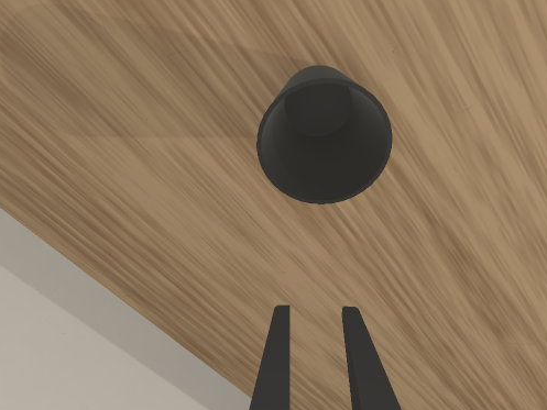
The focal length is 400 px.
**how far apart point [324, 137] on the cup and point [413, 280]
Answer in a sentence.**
The direct distance between point [324, 137] on the cup and point [413, 280] works out to 197 millimeters.

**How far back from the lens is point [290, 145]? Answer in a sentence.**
The range from the camera to point [290, 145] is 321 millimeters.

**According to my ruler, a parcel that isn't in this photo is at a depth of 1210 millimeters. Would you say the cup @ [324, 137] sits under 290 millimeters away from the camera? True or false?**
false

